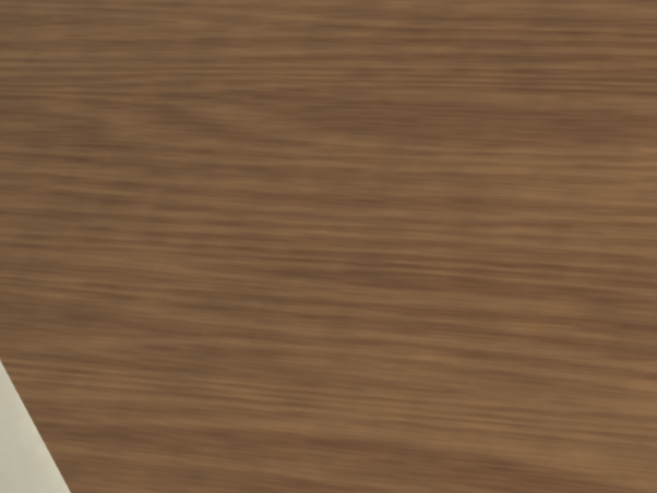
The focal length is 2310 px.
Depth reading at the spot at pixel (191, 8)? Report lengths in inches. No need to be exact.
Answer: I'd estimate 94 inches.
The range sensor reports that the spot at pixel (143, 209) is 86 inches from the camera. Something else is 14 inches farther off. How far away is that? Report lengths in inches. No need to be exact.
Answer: It works out to 100 inches.
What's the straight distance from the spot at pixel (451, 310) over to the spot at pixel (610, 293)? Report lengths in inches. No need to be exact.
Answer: I get 5 inches.
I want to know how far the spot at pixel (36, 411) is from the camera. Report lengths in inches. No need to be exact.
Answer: That's 80 inches.
